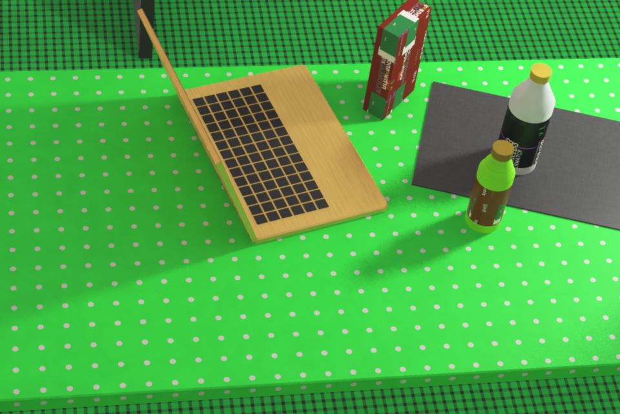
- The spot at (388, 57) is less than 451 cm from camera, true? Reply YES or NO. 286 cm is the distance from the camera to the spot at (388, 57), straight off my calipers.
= YES
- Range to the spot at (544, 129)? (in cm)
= 283
